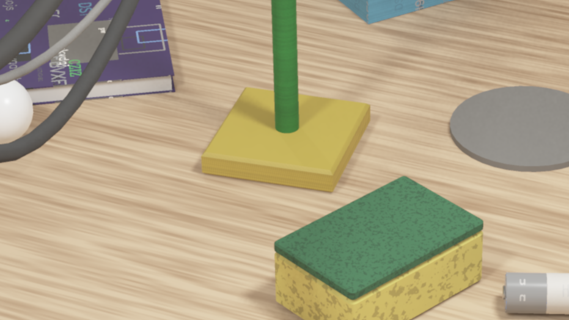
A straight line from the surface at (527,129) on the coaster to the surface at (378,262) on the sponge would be 20.8 centimeters long.
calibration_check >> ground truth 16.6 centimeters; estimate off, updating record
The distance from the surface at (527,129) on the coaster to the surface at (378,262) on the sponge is 16.6 centimeters.
